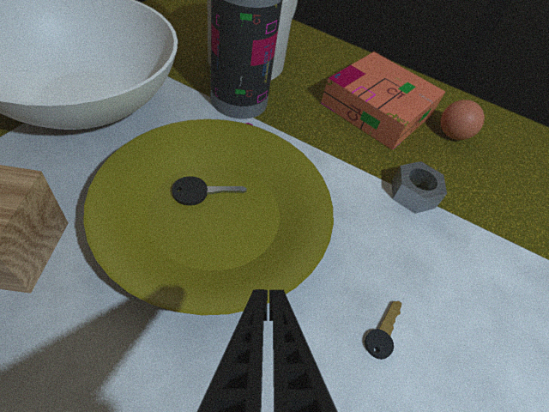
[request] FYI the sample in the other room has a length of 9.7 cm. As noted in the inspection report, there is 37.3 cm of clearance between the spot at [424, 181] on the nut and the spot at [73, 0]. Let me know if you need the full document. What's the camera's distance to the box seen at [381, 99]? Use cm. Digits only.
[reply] 36
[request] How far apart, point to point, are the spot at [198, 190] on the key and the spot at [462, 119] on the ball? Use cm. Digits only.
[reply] 26.3
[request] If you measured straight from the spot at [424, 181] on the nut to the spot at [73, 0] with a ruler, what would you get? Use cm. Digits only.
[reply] 37.3
